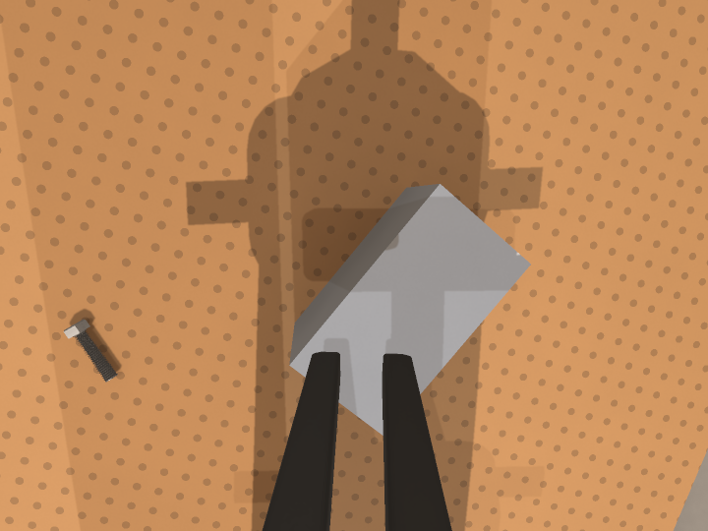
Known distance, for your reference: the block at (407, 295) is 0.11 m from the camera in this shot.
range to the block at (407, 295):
0.11 m.
